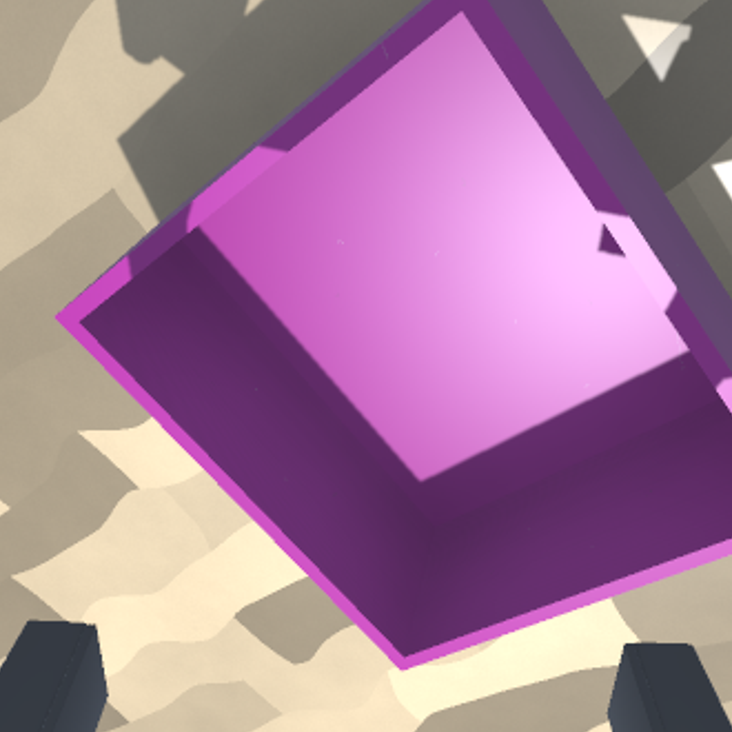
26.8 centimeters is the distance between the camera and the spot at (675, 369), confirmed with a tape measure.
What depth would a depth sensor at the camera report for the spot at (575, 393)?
28.1 centimeters
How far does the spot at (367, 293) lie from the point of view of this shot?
27.9 centimeters
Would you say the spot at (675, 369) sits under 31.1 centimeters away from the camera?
Yes
